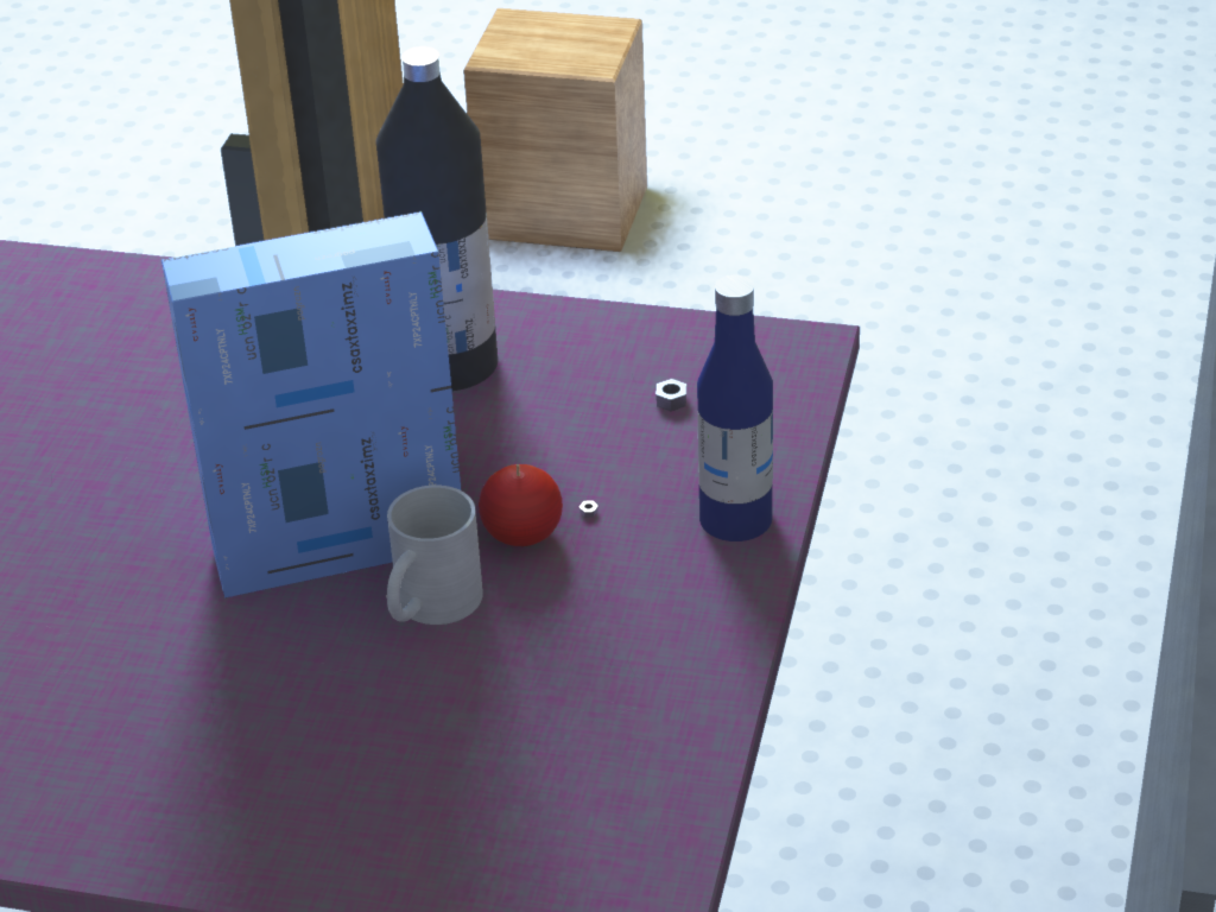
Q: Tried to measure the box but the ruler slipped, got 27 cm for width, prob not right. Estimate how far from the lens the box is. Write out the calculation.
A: Actual size: about 20.1 cm
Endpoints: (191, 428), (450, 382)
Apparent size = sqrt((450 - 191)^2 + (428 - 382)^2) = 263 px
Focal length: about 2460 px
Distance from the camera = focal length * actual size / apparent size = 2460 * 20.1 / 263 = 188.0 cm
